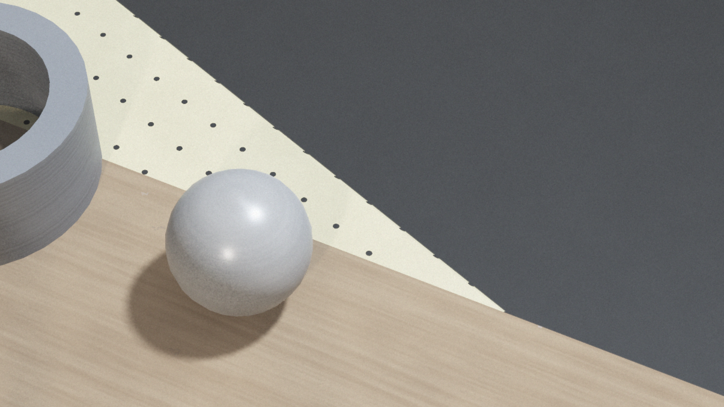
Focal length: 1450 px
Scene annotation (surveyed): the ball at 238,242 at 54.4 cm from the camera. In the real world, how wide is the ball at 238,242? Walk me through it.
Depth = 54.4 cm (your figure)
Edges: (165, 242), (312, 242)
Span in the image = 312 - 165 = 147 px
True span = depth * span in the image / focal length = 54.4 * 147 / 1450 = 5.5 cm
